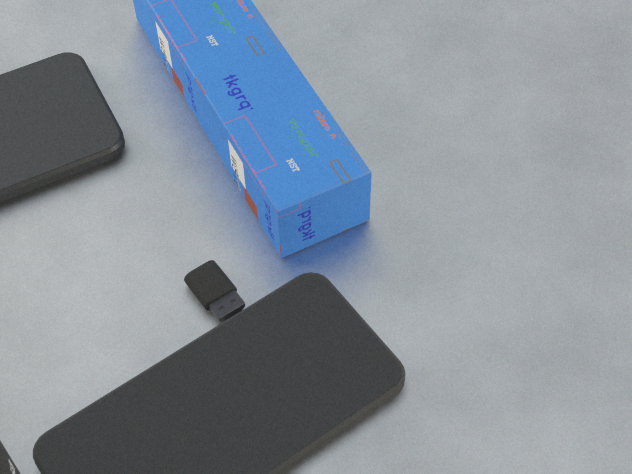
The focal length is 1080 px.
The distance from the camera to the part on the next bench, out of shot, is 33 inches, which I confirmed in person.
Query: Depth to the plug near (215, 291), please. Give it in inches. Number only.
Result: 19.2
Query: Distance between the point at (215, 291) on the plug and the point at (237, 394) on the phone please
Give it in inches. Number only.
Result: 2.1
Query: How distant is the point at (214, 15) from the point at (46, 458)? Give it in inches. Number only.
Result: 9.3
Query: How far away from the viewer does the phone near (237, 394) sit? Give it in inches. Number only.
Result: 18
